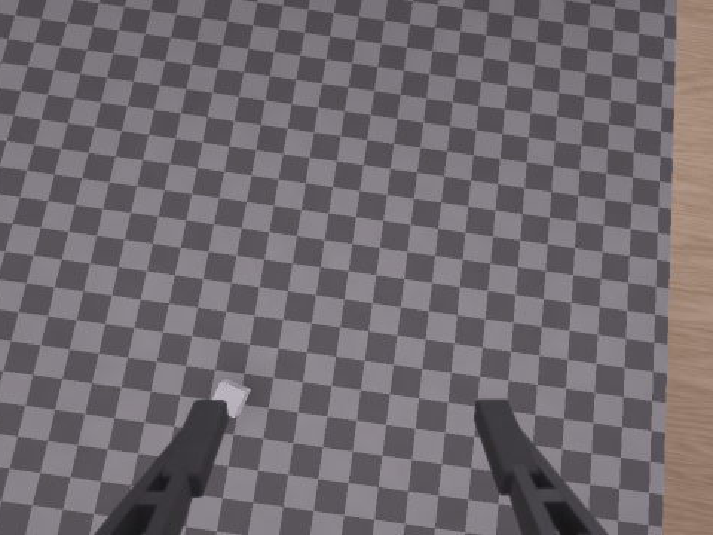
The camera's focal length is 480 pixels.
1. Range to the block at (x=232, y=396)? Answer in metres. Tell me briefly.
Its depth is about 0.354 m.
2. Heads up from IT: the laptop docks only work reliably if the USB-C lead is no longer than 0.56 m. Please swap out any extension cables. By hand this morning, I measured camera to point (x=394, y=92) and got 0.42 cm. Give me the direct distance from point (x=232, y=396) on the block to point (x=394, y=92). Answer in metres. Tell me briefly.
Looks like 0.286 m.
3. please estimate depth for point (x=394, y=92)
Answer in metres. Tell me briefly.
That 0.42 cm doesn't fit this picture. I'd estimate 0.42 m.
